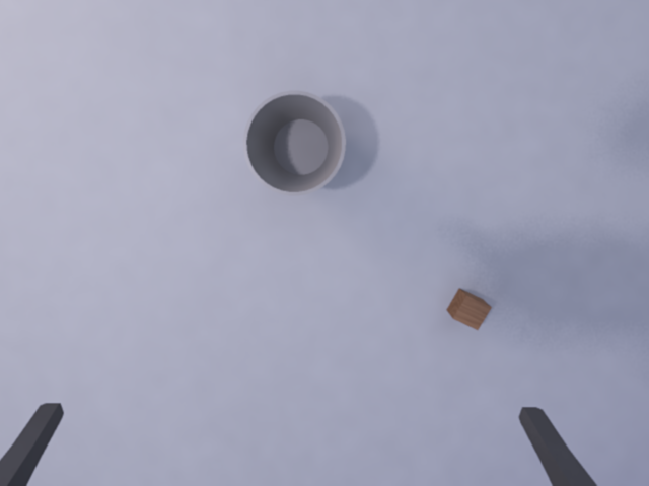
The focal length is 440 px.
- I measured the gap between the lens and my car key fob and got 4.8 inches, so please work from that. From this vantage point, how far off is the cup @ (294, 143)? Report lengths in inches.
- approx. 17.2 inches
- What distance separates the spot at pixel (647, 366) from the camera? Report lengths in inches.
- approx. 18.6 inches
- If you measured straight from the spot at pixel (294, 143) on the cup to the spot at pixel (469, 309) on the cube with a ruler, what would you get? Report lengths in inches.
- approx. 9.3 inches
